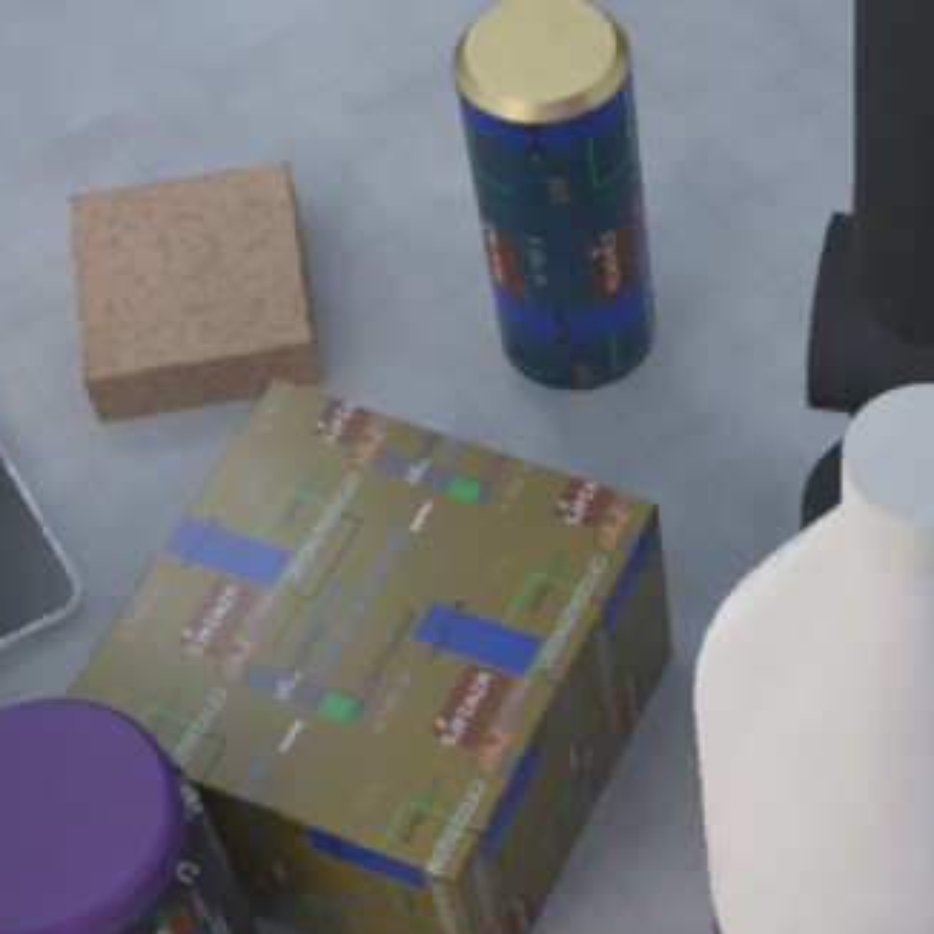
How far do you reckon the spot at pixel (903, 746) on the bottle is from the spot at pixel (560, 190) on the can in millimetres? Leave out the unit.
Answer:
341
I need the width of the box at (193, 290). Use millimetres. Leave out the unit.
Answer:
77
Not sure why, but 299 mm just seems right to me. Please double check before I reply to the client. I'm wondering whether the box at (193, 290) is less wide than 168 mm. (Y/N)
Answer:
Y
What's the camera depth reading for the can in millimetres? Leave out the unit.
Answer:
723
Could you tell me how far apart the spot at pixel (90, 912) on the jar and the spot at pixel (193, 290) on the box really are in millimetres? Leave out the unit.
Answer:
299
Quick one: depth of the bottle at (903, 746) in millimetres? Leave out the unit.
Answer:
436
